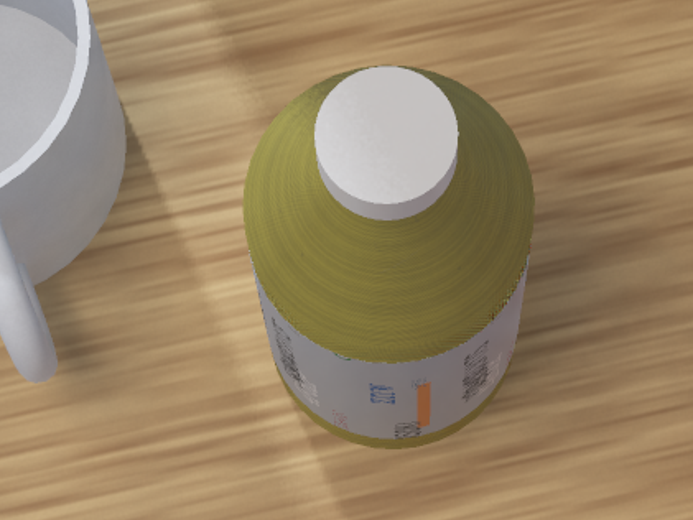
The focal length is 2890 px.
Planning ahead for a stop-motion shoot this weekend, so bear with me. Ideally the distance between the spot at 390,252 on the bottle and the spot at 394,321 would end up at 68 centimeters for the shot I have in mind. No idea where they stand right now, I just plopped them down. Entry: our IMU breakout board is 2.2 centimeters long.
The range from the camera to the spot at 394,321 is 64.2 centimeters.
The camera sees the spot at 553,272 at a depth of 77.9 centimeters.
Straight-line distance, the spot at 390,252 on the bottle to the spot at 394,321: 2.2 centimeters.
